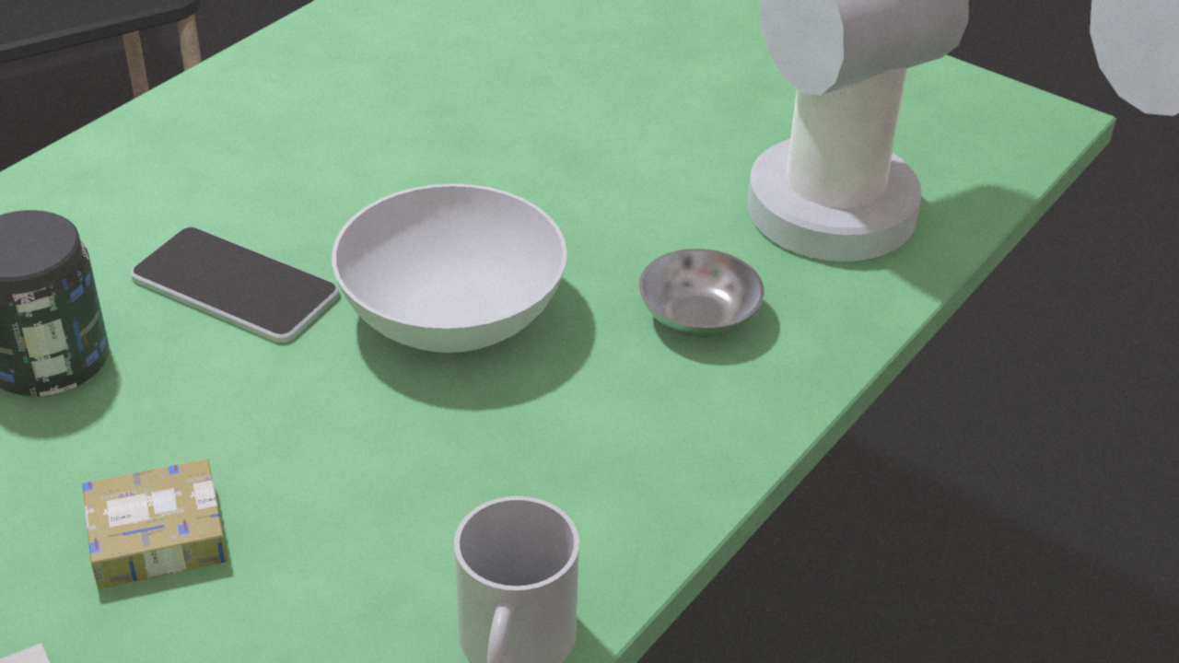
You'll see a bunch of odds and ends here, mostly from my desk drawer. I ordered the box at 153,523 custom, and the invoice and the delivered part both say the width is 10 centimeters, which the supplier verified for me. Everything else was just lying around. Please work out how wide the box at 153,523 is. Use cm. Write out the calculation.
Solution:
Physical size ≈ 10.0 cm (from the question)
Answer: 10.0 cm
